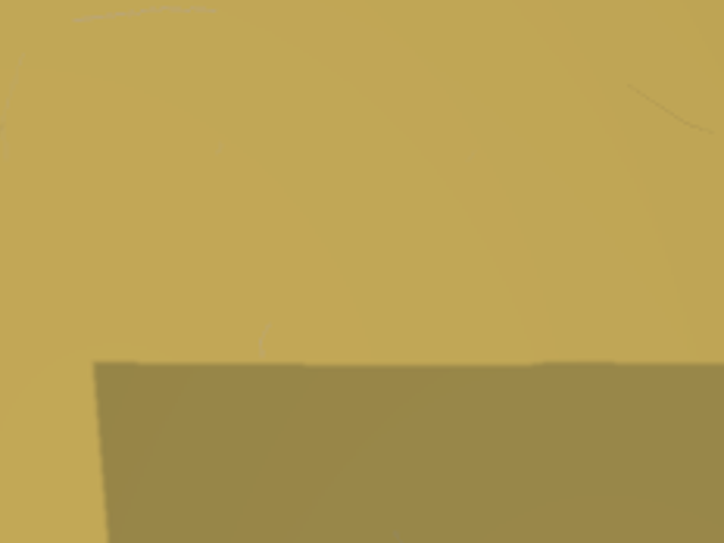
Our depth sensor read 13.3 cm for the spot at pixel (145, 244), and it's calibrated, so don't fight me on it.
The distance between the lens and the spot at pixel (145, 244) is 13.3 cm.
